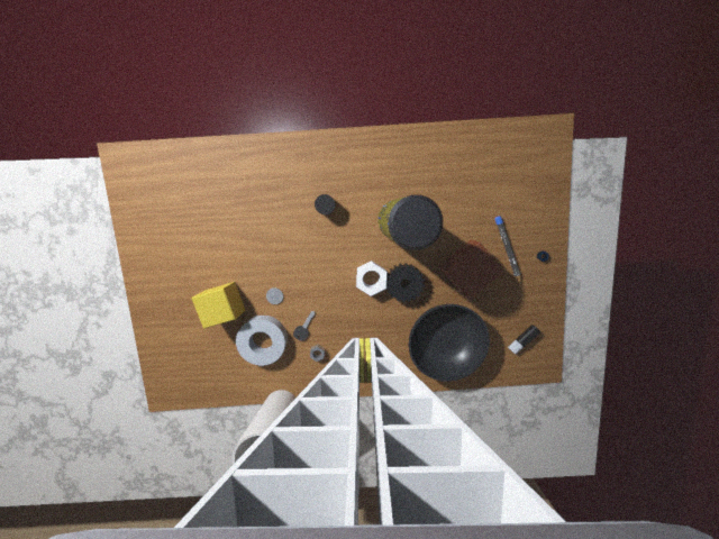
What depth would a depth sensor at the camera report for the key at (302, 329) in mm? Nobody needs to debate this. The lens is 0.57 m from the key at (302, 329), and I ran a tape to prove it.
570
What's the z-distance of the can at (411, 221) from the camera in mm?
382
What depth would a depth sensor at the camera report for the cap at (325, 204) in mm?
509
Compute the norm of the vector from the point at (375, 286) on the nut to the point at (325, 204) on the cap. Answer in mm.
155
